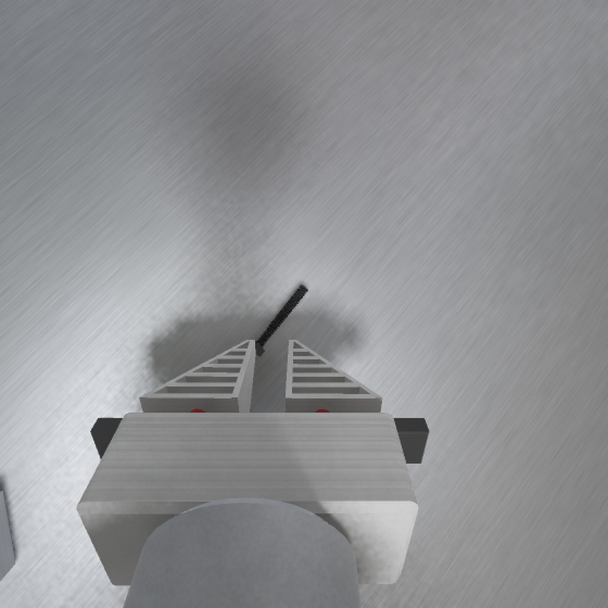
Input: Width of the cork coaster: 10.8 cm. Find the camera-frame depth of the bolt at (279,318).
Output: About 17.7 cm.
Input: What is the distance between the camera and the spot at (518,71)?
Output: About 21.9 cm.
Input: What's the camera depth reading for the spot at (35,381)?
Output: About 15.9 cm.
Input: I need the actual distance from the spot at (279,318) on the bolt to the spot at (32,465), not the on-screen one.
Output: About 11.7 cm.
